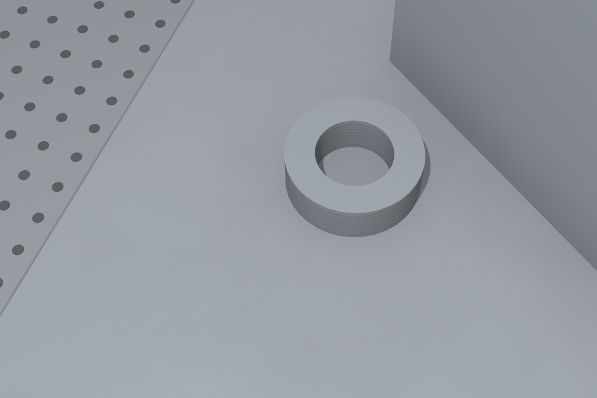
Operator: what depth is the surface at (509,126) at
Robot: approx. 38.6 cm
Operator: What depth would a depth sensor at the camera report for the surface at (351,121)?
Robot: approx. 40.3 cm
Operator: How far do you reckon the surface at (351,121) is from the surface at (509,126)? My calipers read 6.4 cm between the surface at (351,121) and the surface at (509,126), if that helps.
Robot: 6.4 cm
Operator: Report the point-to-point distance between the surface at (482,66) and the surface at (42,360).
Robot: approx. 20.3 cm
